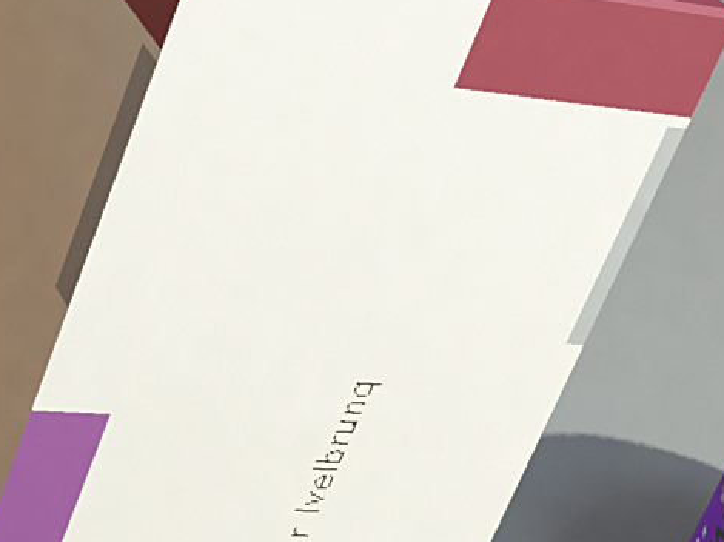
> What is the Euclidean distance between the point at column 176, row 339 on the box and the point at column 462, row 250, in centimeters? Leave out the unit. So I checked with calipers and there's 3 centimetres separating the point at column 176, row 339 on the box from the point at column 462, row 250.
3
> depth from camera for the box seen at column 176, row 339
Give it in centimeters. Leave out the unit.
26.3
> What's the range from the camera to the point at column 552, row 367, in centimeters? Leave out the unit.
28.7
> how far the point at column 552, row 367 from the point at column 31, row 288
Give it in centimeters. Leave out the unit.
5.7
